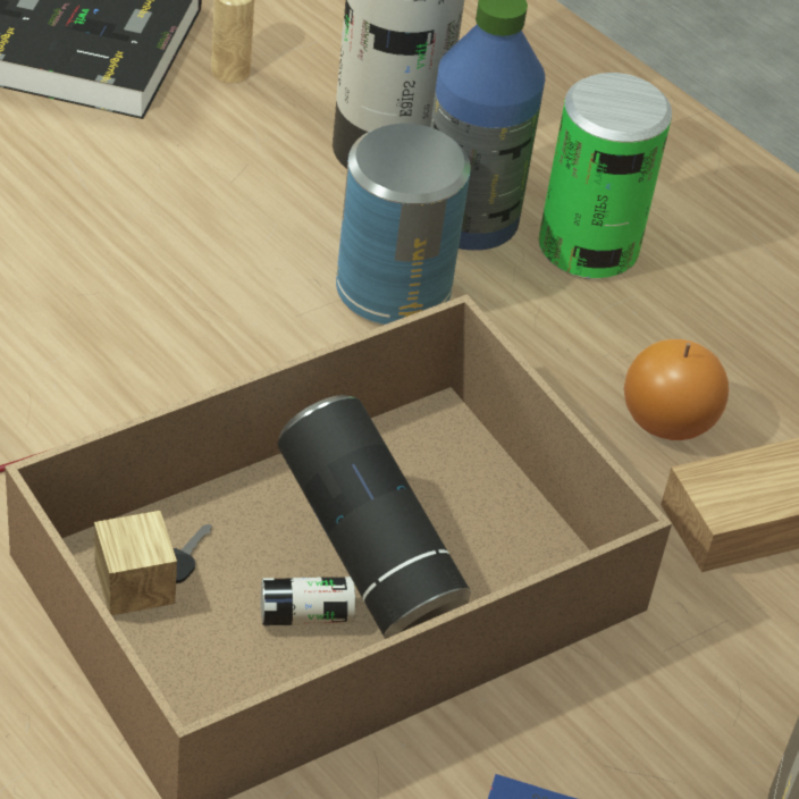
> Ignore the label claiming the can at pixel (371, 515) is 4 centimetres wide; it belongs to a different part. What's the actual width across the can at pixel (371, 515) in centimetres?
approximately 5.2 cm
